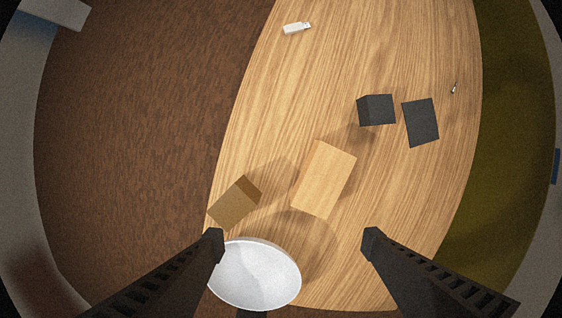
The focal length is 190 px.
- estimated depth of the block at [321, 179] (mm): 234
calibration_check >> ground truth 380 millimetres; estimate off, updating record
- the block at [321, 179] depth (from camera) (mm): 380
